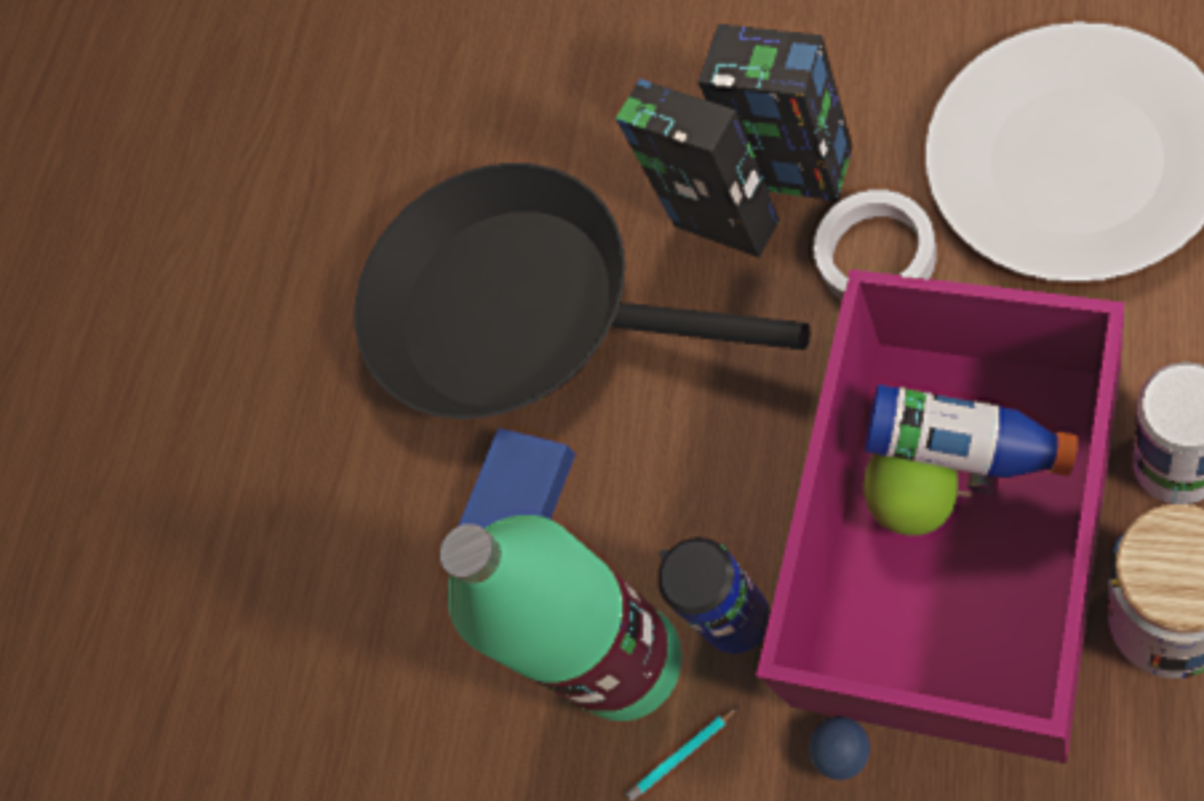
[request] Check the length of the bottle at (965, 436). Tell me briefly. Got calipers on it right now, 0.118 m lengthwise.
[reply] Along its longest axis, the bottle at (965, 436) measures 0.118 m.
